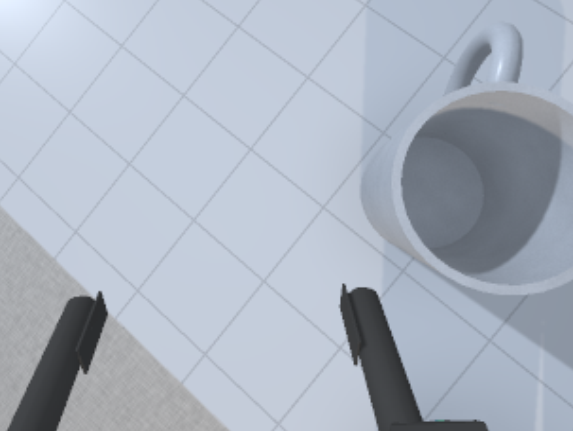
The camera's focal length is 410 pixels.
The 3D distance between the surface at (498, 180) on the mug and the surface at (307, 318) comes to 0.122 m.
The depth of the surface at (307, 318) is 0.239 m.
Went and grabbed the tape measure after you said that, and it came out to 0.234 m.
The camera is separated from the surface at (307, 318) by 0.234 m.
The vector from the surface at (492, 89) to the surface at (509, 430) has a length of 0.181 m.
